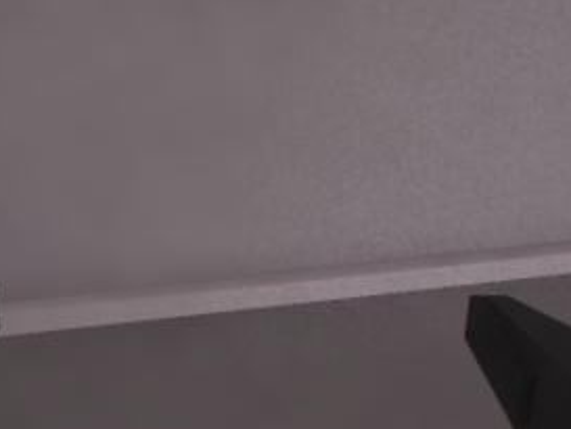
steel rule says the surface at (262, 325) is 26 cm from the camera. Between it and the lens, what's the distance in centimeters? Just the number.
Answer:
26
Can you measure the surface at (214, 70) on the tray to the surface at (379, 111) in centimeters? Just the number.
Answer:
6.2
